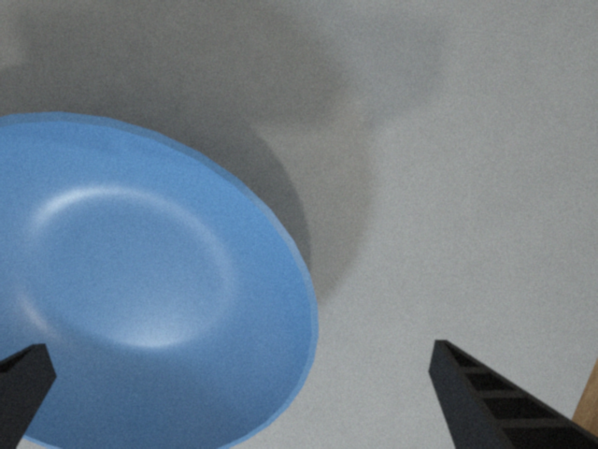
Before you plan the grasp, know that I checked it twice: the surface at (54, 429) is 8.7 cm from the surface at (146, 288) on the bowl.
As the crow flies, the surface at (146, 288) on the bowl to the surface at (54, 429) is 8.7 cm.
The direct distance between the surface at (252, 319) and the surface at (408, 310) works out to 8.2 cm.
